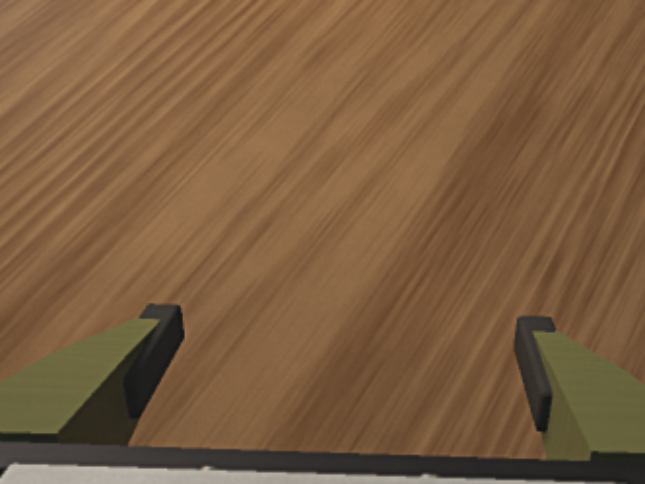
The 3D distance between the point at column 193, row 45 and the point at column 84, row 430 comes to 9 inches.
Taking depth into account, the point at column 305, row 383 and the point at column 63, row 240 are 4 inches apart.
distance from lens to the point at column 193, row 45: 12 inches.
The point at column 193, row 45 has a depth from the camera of 12 inches.
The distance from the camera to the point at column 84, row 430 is 5 inches.
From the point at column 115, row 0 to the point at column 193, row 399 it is 8 inches.
